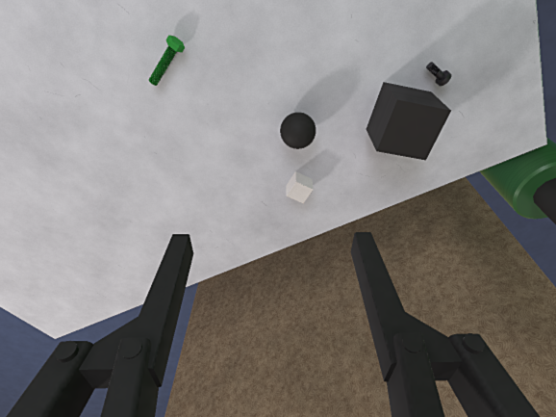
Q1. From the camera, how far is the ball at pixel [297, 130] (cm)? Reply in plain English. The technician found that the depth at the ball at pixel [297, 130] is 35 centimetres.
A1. It's 35 centimetres, as stated.

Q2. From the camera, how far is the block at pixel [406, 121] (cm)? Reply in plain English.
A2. Depth: 32.5 centimetres.

